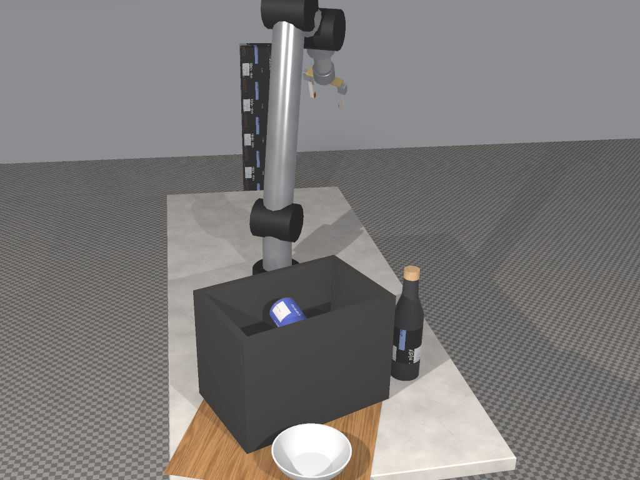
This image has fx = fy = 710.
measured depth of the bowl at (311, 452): 47 in
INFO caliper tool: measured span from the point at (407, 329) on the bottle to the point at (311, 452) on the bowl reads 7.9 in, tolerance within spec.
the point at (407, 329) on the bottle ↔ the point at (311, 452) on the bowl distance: 7.9 in
